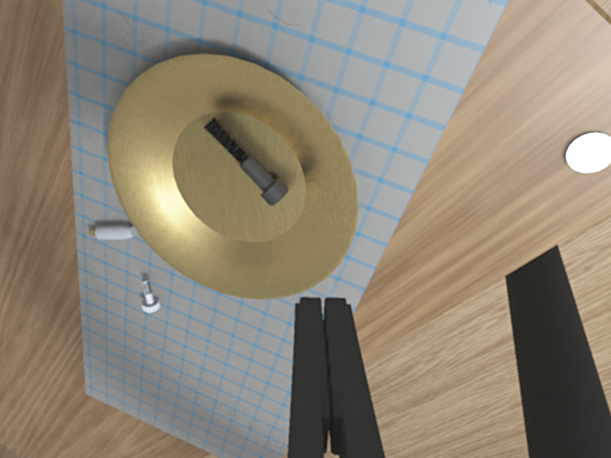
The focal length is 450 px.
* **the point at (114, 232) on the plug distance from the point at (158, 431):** 28.3 centimetres.
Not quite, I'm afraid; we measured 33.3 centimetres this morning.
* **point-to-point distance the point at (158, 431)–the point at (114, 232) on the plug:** 33.3 centimetres.
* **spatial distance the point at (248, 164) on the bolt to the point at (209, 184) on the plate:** 5.1 centimetres.
